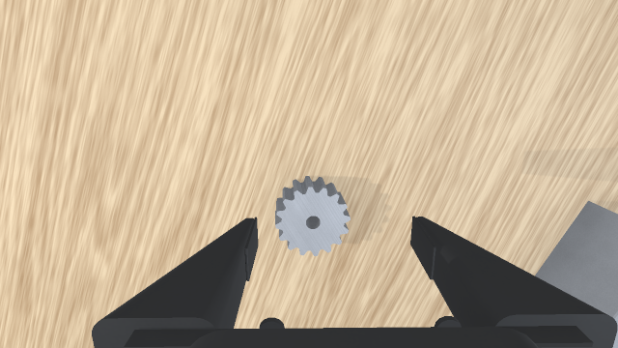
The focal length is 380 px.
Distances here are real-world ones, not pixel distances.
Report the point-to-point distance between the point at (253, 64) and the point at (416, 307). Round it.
8 in
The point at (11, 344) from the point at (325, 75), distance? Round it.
11 in
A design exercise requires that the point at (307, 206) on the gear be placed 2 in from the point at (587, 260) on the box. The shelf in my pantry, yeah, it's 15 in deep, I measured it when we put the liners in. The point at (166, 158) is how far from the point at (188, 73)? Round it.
2 in
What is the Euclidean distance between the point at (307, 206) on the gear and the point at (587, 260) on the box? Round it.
7 in
